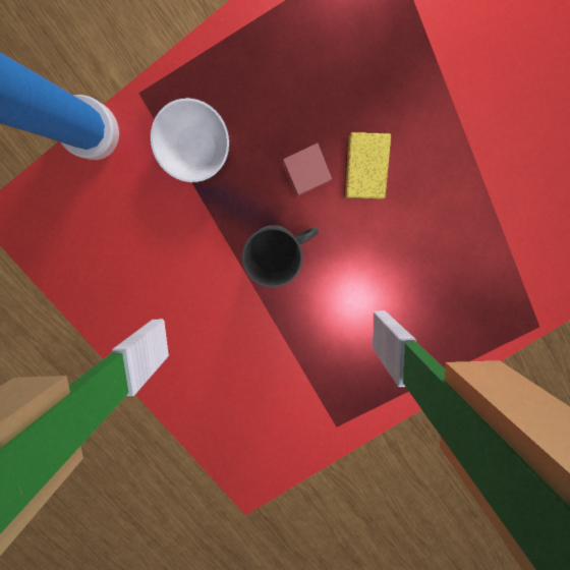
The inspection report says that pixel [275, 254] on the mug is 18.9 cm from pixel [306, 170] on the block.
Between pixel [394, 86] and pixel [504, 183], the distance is 31.3 cm.
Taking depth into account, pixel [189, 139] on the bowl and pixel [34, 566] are 320.4 cm apart.
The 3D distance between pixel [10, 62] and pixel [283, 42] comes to 44.3 cm.
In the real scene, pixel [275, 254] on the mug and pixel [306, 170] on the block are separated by 18.9 cm, point to point.
